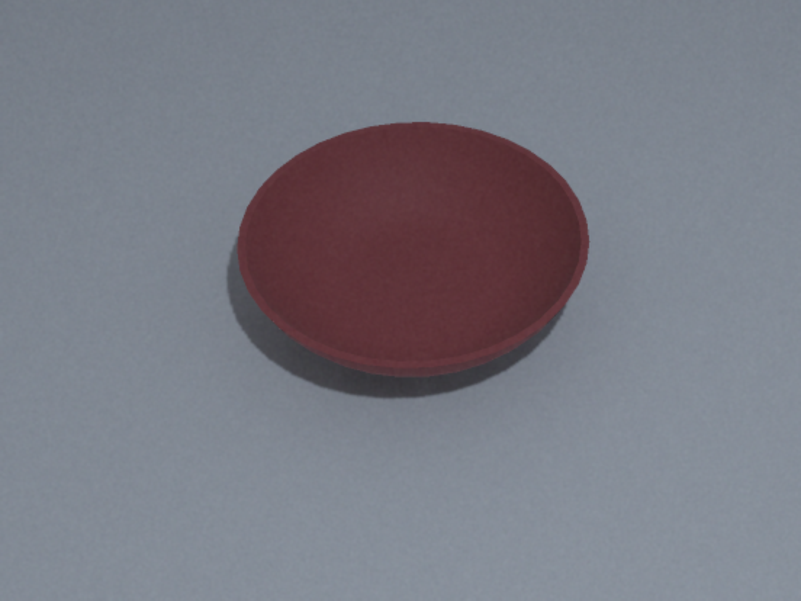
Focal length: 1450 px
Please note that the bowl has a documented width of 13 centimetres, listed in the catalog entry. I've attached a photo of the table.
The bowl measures 13 centimetres across.
